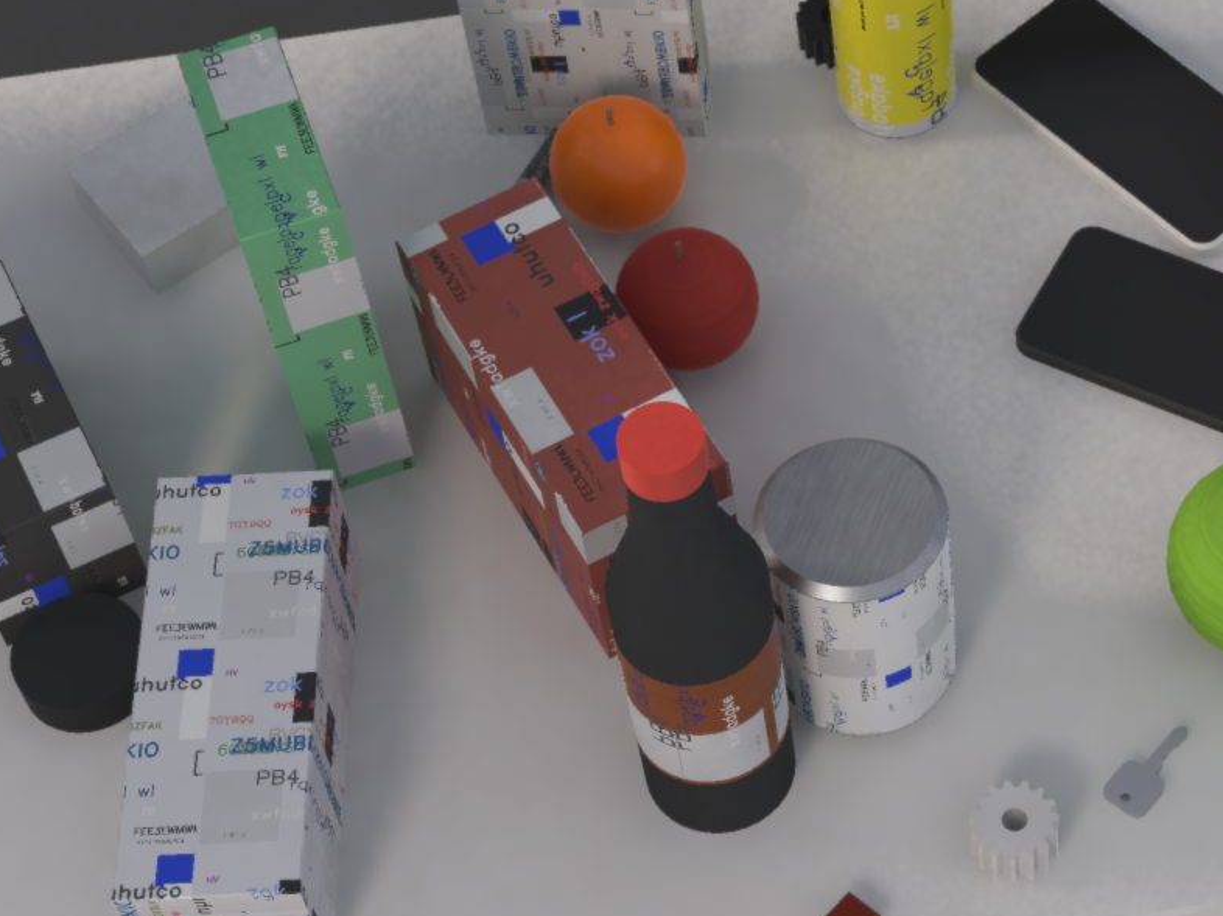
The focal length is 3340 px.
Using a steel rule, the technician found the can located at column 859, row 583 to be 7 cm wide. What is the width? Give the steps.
True size ≈ 7.0 cm (given)
There's nothing to calculate: the width is 7.0 cm.
